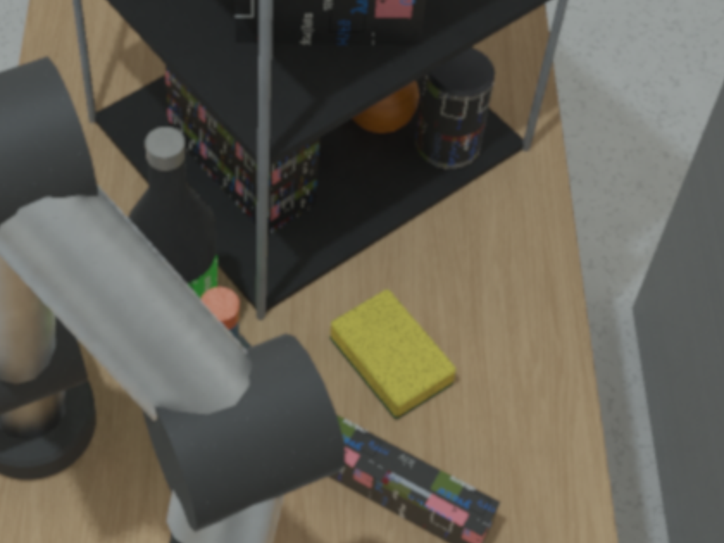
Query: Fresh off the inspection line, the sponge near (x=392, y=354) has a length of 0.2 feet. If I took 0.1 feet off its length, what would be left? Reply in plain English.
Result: It works out to 0.1 feet.
